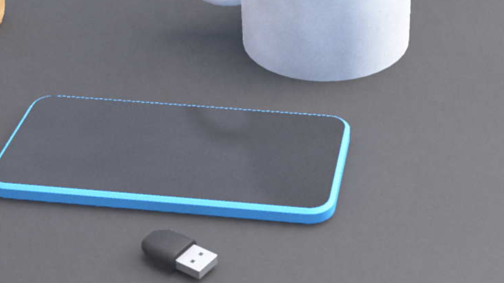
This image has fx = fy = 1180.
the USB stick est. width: 1.6 cm
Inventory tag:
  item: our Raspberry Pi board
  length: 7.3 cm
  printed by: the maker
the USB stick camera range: 47 cm
